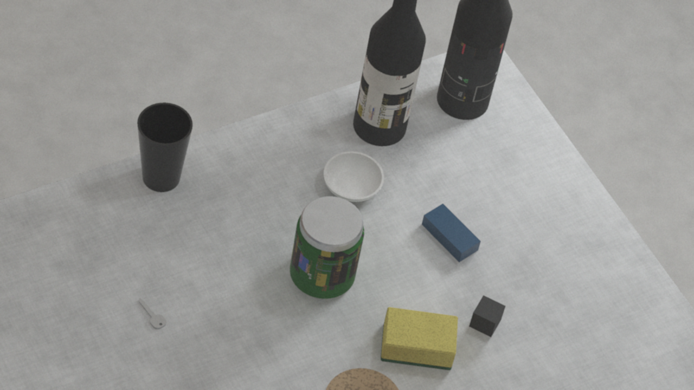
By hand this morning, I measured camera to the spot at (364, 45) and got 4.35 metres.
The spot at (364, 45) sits 4.35 metres from the camera.
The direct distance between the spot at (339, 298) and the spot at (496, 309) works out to 0.24 metres.
